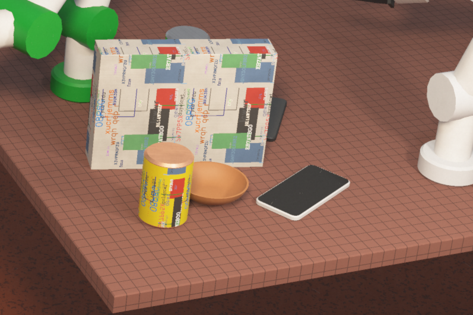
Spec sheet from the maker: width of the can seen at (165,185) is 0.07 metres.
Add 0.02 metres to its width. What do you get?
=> 0.09 metres
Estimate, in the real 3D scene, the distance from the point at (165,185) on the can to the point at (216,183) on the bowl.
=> Approx. 0.17 metres
